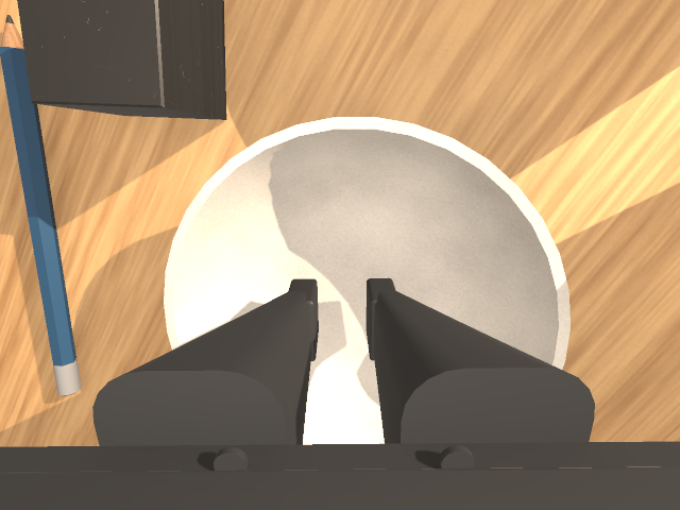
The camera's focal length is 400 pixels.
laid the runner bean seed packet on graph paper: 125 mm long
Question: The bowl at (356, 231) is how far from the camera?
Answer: about 140 mm

